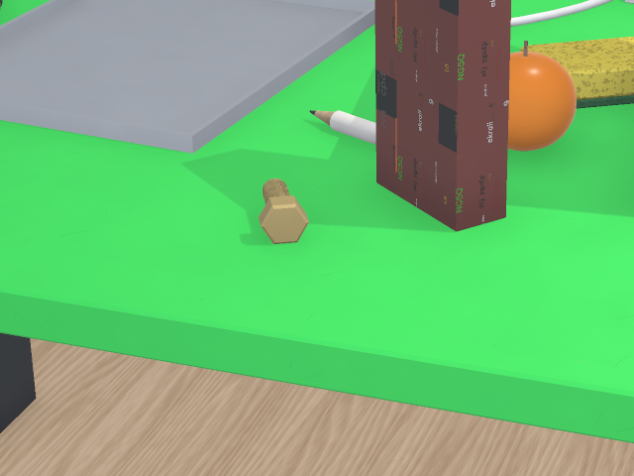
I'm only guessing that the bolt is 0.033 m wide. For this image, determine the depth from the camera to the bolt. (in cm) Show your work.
True size ≈ 2.5 cm
Opposite edges: (261, 225), (296, 201)
Size in pixels = sqrt((296 - 261)^2 + (225 - 201)^2) = 42 px
Focal length ≈ 1810 px
Depth = focal length * true size / size in pixels = 1810 * 2.5 / 42 = 107.7 cm
